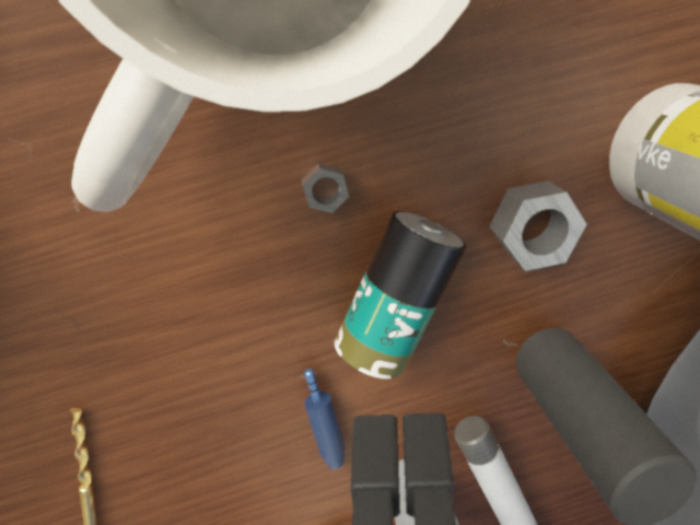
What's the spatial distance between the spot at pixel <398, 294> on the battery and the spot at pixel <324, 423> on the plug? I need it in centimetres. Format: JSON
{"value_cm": 6.6}
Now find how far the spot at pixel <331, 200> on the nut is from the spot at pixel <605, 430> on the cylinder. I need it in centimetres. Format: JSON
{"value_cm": 11}
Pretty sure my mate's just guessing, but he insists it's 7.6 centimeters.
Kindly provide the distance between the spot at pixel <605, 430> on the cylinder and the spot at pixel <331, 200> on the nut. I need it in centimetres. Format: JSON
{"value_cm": 11}
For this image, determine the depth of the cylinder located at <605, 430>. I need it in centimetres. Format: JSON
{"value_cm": 16.1}
